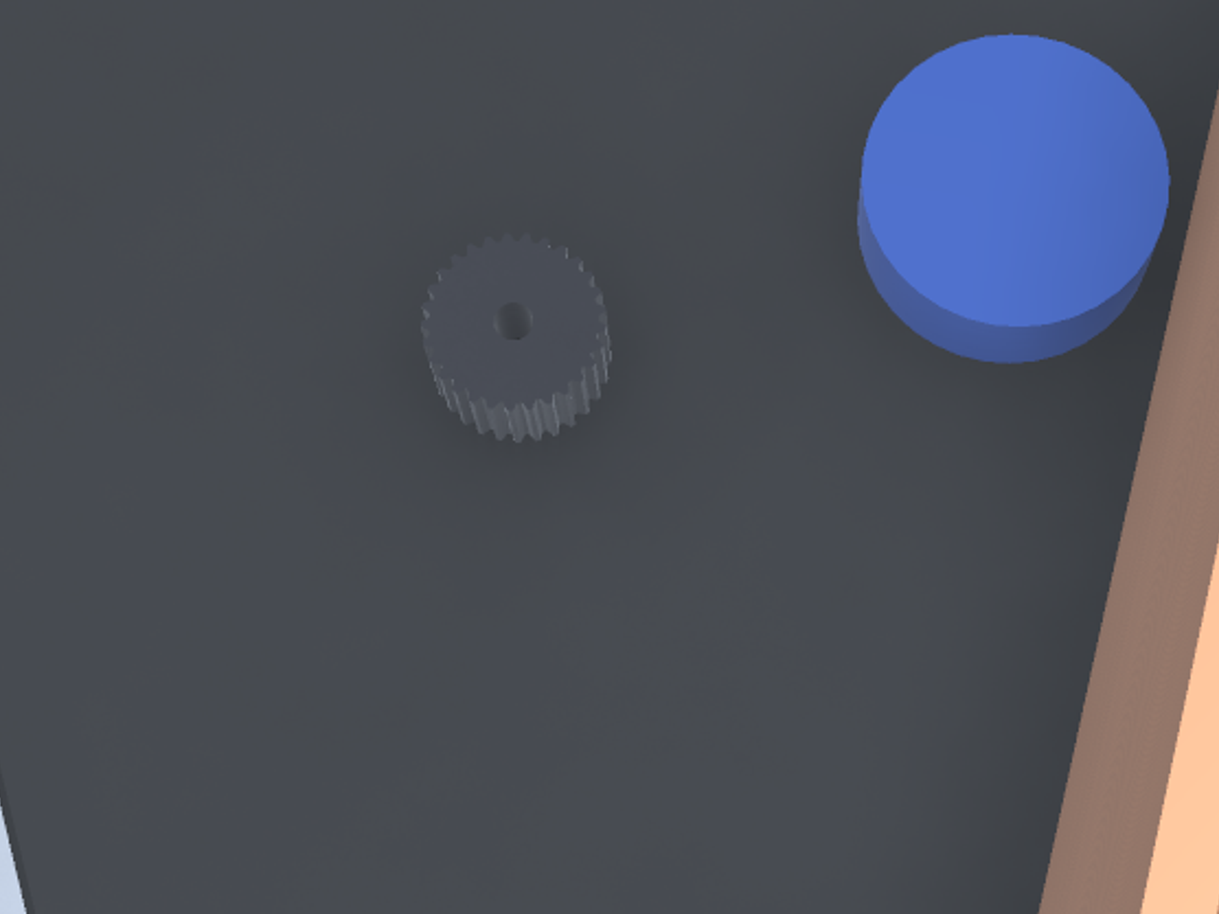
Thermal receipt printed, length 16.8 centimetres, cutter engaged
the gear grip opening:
3.4 centimetres
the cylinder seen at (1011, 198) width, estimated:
5.8 centimetres
